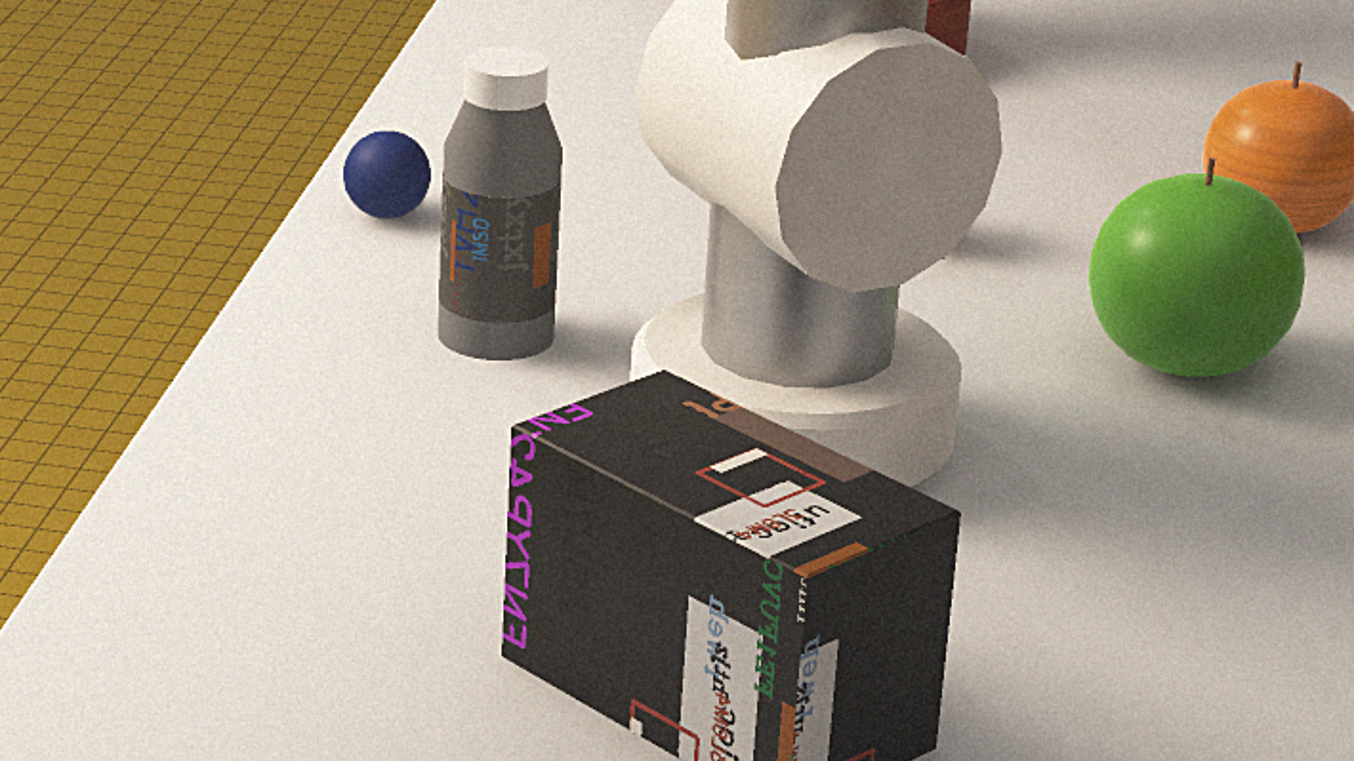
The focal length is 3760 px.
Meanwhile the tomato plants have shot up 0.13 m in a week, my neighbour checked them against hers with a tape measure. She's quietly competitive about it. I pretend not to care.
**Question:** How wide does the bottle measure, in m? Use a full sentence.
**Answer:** The span of the bottle from edge to edge is 0.04 m.

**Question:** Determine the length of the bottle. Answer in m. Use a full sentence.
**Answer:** The overall length of the bottle works out to 0.11 m.

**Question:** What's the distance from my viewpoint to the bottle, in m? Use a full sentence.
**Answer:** The bottle has a depth from the camera of 1.34 m.

